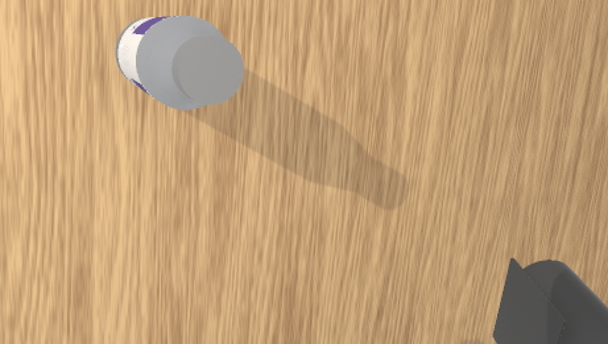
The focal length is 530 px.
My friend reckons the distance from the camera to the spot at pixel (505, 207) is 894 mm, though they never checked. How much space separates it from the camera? ~537 mm
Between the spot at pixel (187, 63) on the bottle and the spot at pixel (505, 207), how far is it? ~402 mm
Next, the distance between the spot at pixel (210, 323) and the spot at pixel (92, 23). ~247 mm
